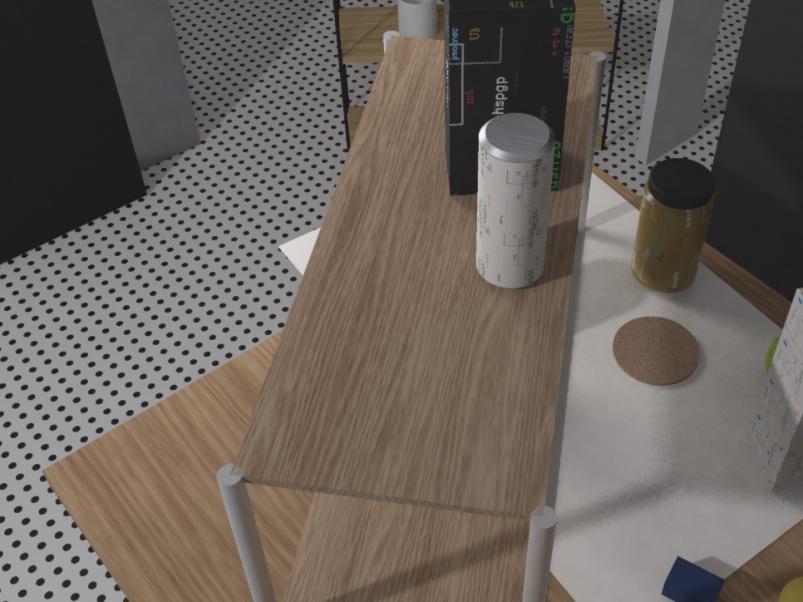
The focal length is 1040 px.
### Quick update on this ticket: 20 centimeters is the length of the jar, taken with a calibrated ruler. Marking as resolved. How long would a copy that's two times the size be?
40 centimeters.

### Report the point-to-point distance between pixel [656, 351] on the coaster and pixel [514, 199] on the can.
53.5 centimeters.

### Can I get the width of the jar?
9.5 centimeters.

